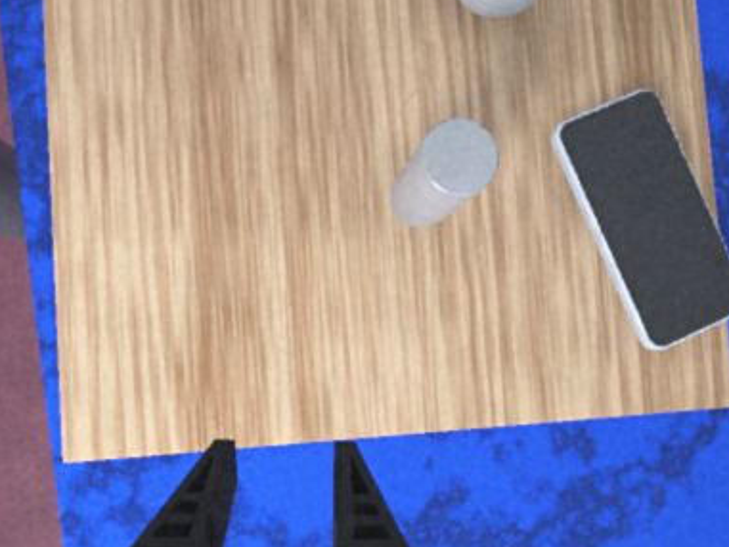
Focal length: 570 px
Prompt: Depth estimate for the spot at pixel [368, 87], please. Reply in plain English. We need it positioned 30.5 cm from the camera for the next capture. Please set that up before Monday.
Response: Roughly 33.3 cm.

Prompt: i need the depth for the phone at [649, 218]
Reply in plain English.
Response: Around 34 cm.

